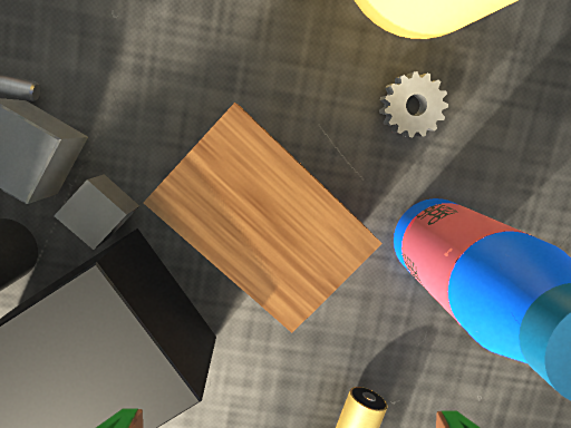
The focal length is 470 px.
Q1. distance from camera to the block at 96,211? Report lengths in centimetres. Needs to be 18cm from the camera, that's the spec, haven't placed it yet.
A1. 21.4

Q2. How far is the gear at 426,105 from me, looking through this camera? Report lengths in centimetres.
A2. 22.4

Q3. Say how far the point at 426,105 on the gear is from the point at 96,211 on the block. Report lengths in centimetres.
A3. 16.1

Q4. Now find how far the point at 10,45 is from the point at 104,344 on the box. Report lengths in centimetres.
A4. 14.7

